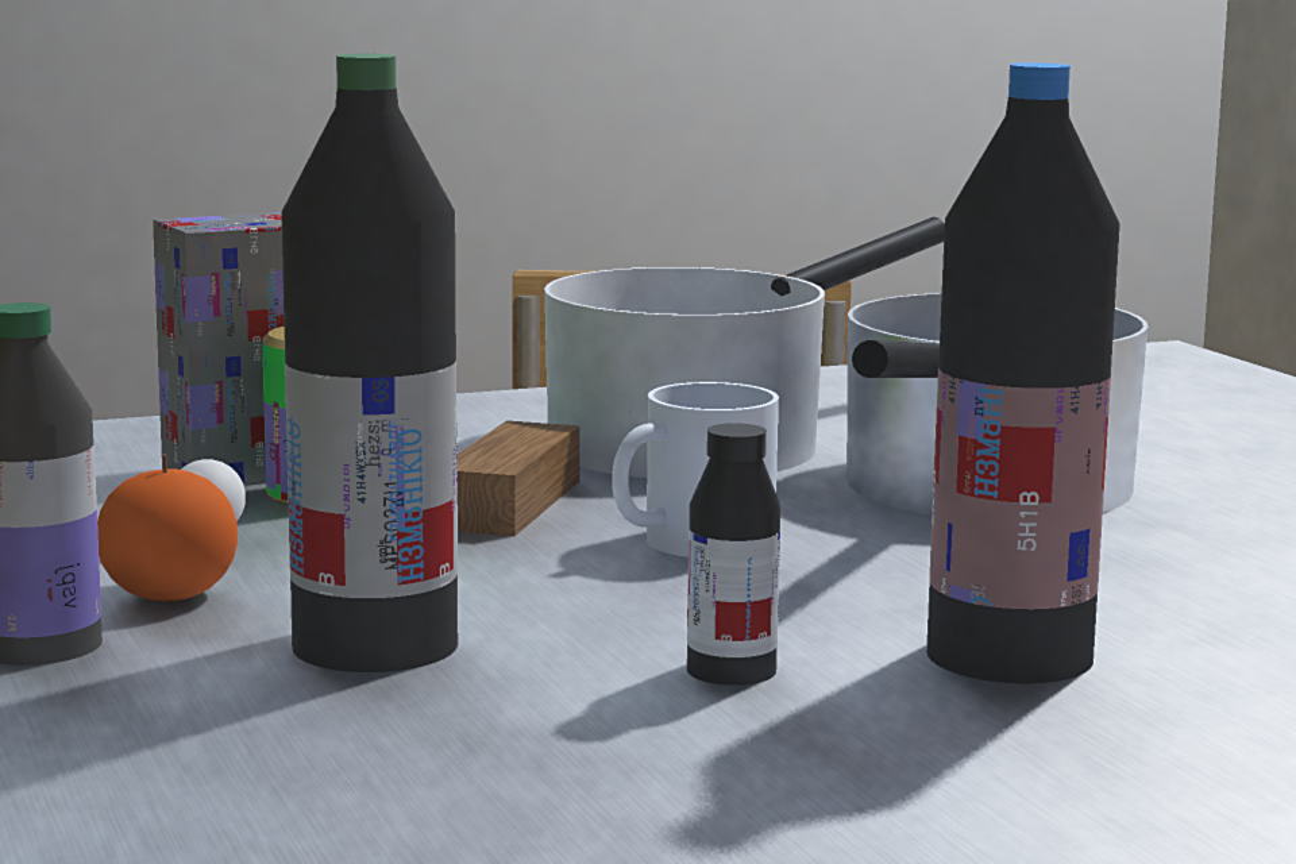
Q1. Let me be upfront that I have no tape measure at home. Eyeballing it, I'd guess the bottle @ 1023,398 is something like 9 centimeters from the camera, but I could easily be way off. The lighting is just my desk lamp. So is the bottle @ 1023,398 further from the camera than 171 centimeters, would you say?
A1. no

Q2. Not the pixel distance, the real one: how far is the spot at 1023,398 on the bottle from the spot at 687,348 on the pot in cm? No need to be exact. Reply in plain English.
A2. Measured in 3D, the distance from the spot at 1023,398 on the bottle to the spot at 687,348 on the pot is 44 centimeters.

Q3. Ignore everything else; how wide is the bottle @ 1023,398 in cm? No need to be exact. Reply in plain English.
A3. Measured across, the bottle @ 1023,398 comes to 9 centimeters.

